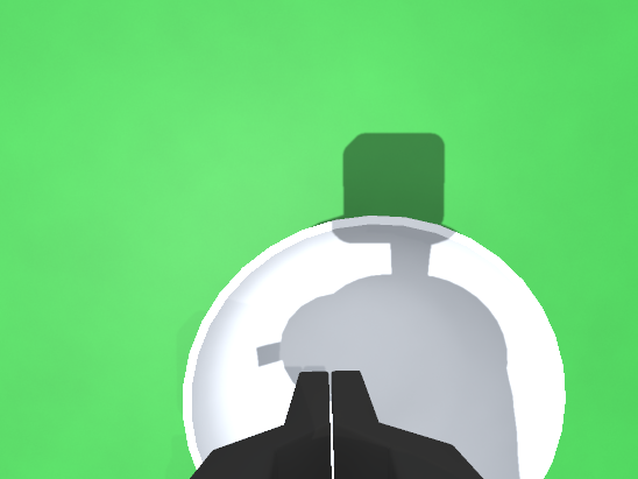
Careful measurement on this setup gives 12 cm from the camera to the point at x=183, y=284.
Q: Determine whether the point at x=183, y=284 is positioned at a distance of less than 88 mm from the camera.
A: No.
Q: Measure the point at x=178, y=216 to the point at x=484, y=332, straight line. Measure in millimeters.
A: 105 mm
